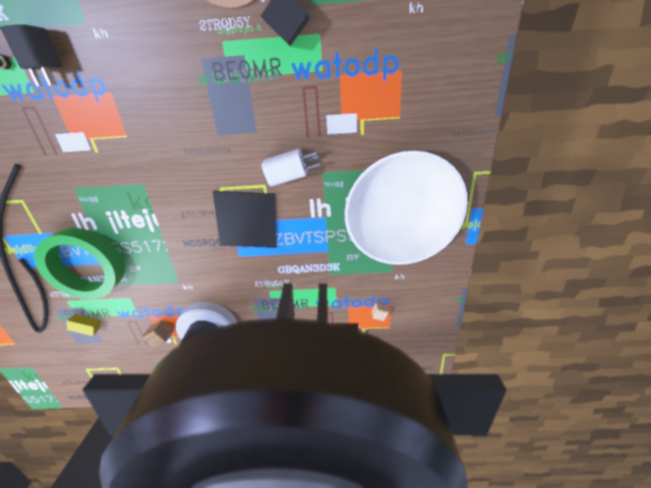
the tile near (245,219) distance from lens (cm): 39.6
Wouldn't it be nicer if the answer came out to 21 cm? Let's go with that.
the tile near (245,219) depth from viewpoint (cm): 39.6
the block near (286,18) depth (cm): 27.4
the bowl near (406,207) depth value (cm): 38.8
